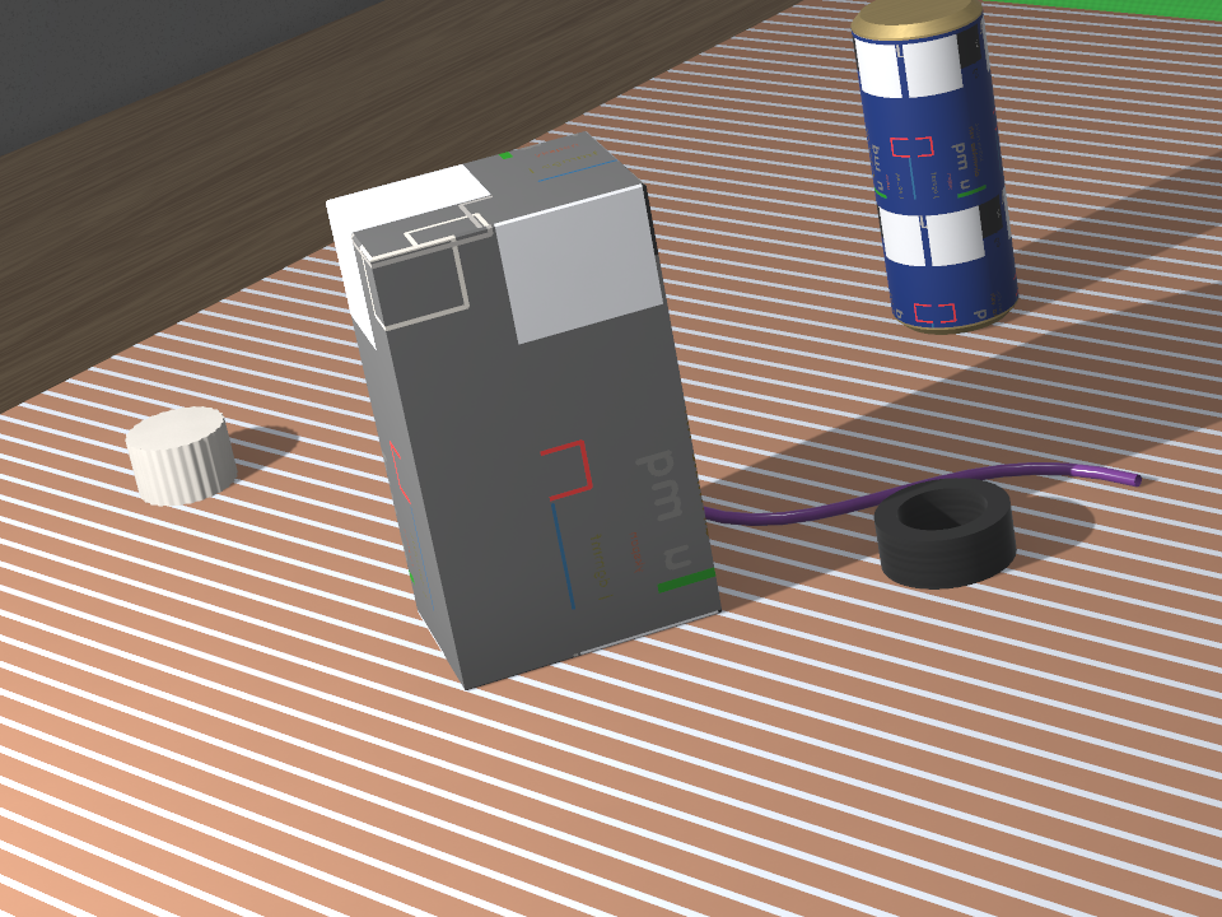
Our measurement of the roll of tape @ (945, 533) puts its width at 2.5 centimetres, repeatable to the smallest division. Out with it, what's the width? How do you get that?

Physical size = 2.5 cm (your figure)
So the width is 2.5 cm.
